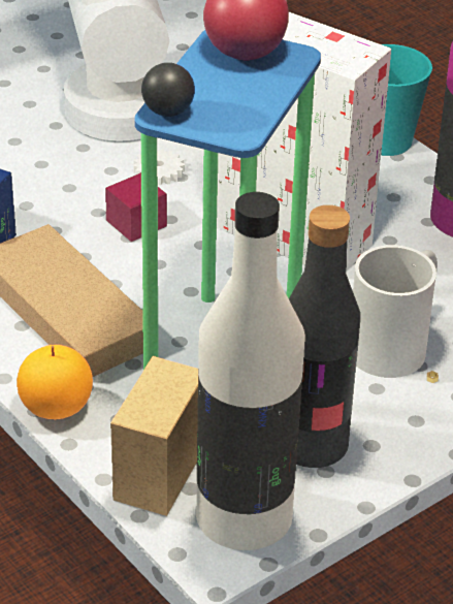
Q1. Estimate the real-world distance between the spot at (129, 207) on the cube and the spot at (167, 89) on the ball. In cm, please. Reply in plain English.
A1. My estimate is 34.3 cm.

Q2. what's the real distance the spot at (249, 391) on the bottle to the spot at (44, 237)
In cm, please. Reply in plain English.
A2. They're about 42 cm apart.

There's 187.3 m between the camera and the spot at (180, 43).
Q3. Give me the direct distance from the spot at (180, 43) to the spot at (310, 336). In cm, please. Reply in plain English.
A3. My estimate is 67.9 cm.

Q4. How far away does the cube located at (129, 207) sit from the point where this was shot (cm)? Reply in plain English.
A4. Around 156.8 cm.

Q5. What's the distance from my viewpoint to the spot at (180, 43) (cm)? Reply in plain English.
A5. Roughly 187.3 cm. The 187.3 m figure must have the wrong number or unit.

